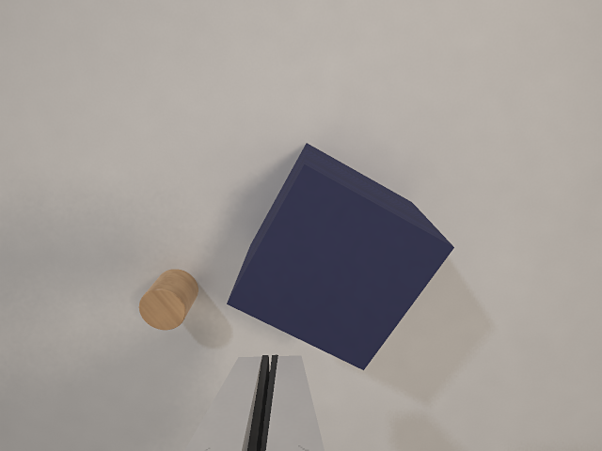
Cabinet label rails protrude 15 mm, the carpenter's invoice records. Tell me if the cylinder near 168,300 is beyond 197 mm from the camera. No.
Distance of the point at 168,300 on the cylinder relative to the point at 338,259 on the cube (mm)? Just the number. 81
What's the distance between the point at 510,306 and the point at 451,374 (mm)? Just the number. 44
